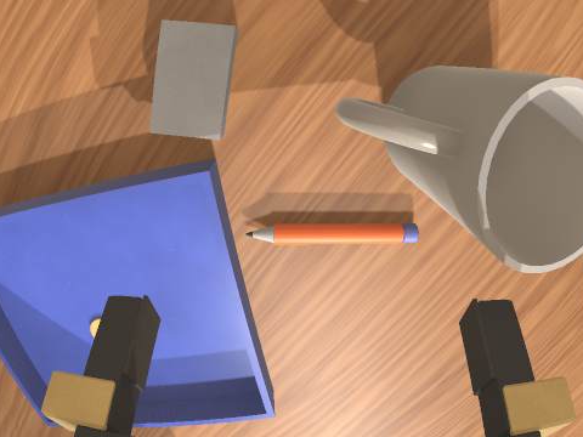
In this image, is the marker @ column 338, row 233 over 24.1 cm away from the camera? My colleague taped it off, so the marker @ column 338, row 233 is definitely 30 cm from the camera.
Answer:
Yes.
